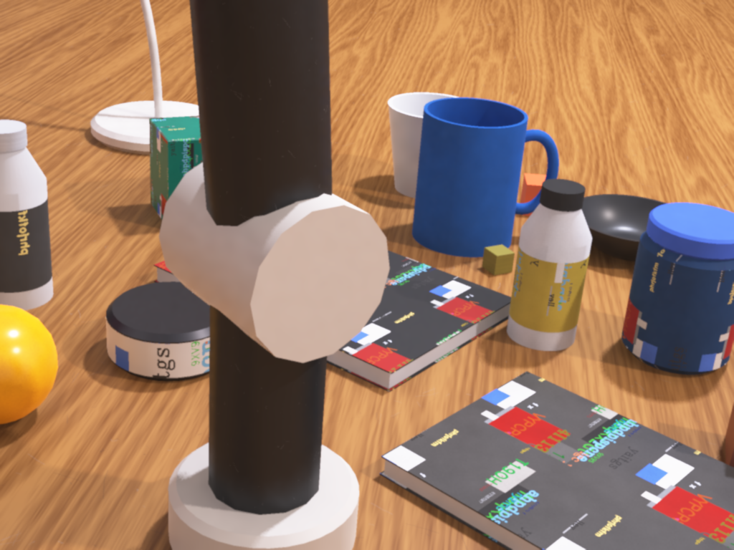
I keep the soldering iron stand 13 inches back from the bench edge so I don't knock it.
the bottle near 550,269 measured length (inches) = 4.9
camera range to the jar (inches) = 28.7
